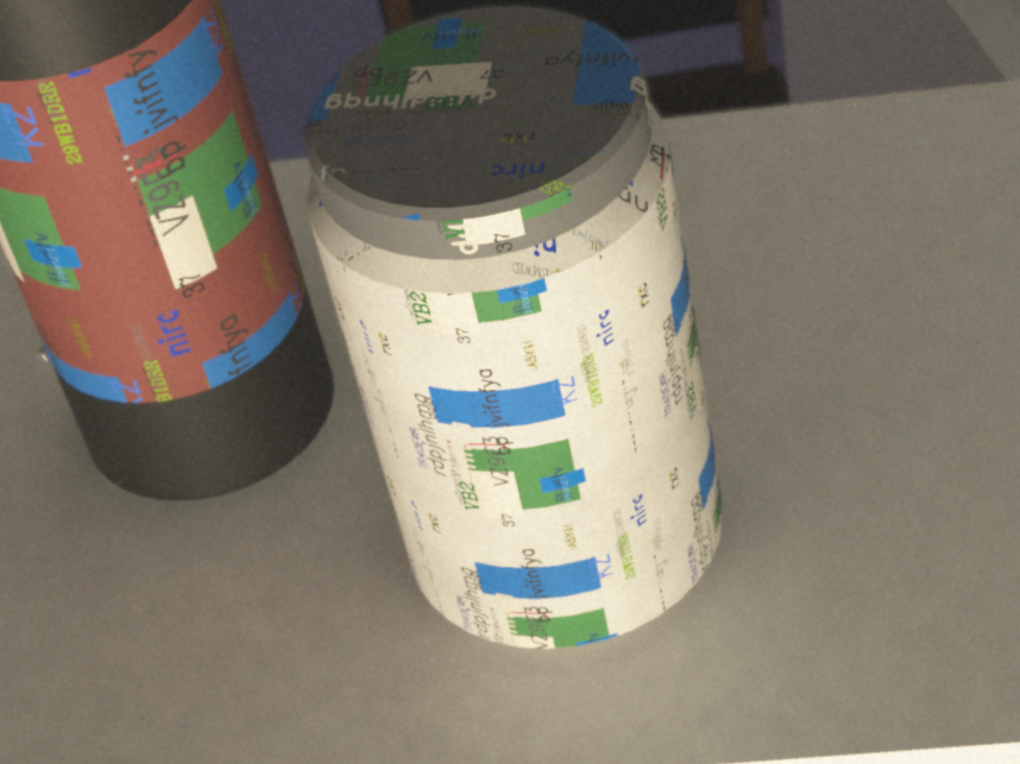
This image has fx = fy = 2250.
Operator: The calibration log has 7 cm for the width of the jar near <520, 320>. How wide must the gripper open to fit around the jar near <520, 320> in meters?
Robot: 0.07 m
